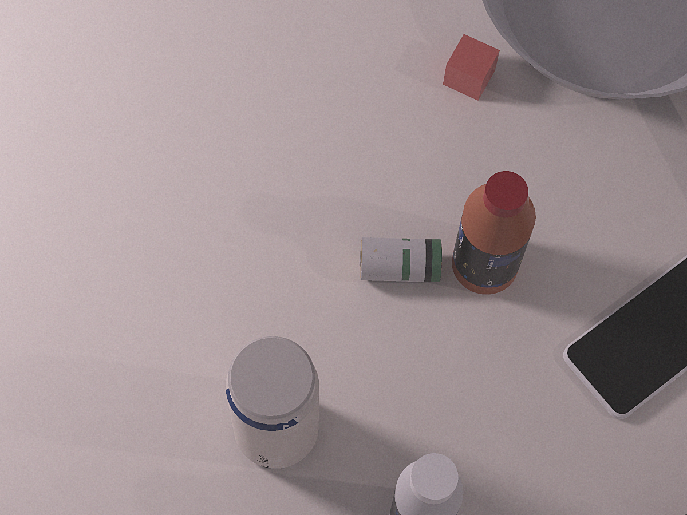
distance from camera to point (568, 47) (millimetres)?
1167 millimetres
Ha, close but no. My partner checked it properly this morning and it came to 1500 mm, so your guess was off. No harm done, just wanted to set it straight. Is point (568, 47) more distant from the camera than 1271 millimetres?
Yep
